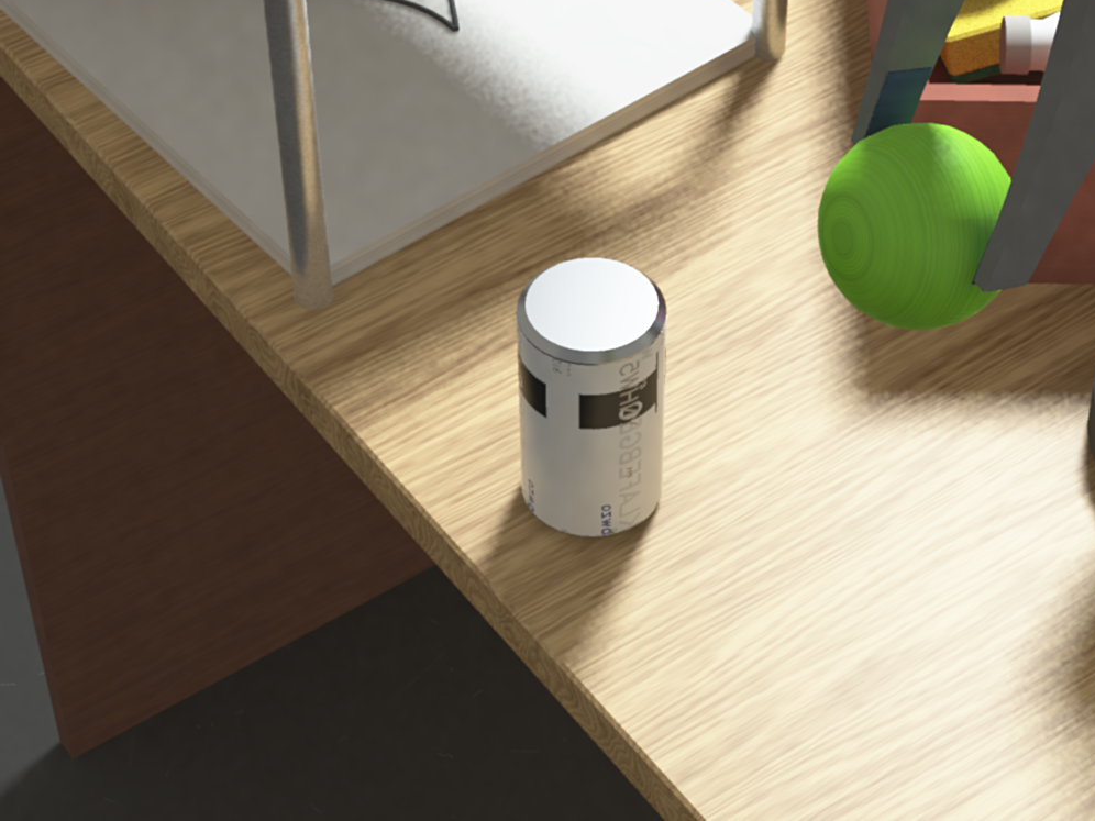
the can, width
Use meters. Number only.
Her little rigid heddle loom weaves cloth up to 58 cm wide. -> 0.06
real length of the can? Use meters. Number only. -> 0.13
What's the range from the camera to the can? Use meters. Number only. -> 1.24
